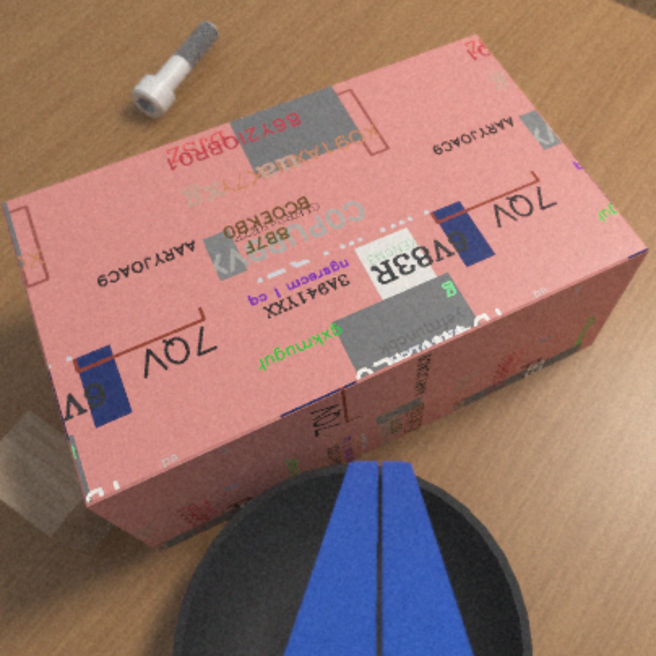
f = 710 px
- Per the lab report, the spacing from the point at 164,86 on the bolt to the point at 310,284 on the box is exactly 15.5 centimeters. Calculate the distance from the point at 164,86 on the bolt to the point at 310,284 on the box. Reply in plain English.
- It comes to 15.5 centimeters.
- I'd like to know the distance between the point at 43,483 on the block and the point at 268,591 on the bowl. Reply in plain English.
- 7.3 centimeters
